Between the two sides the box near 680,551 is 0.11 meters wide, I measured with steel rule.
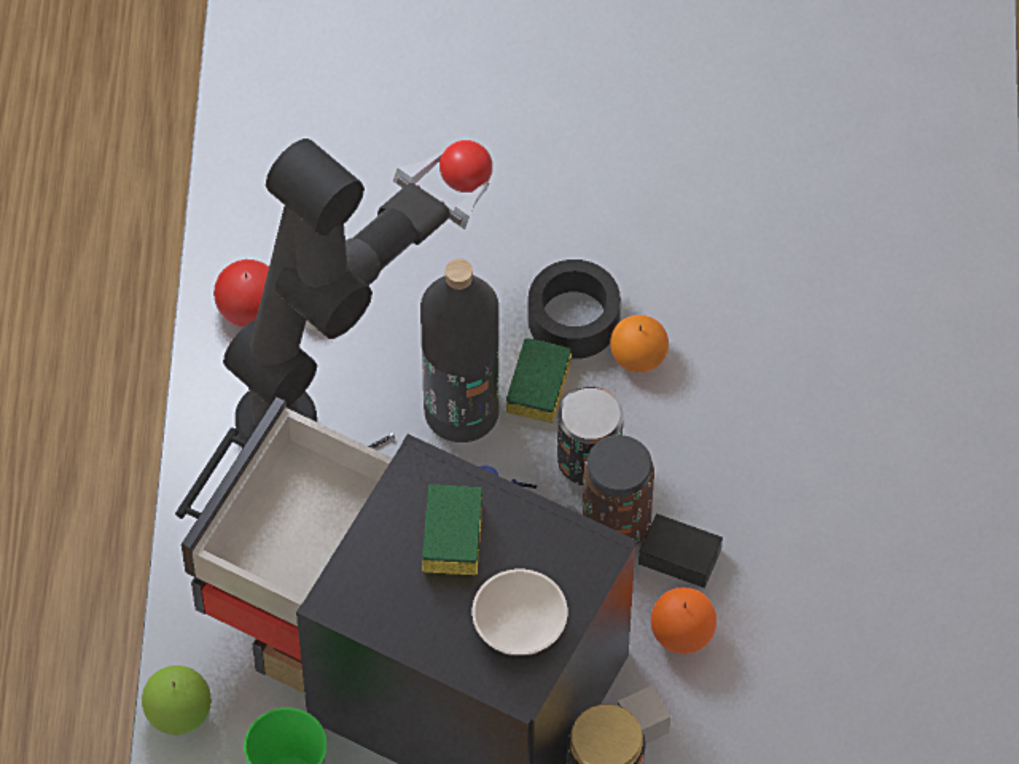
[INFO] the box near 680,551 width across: 0.11 meters
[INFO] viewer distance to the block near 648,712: 5.68 meters
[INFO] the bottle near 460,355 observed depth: 5.74 meters
